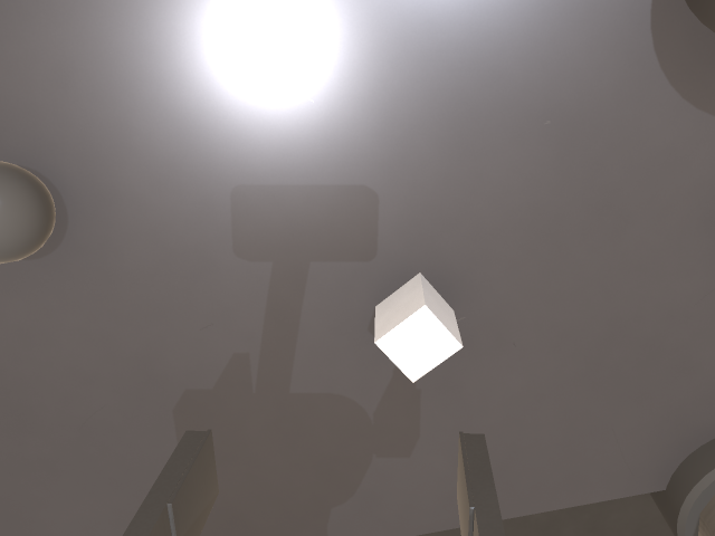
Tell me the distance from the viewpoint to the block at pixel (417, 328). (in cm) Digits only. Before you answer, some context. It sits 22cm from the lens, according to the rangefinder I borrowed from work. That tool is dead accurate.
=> 22
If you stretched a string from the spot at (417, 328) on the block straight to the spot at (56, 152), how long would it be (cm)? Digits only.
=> 15.3
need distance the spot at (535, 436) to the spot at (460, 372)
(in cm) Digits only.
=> 5
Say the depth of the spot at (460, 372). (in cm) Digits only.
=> 26.4
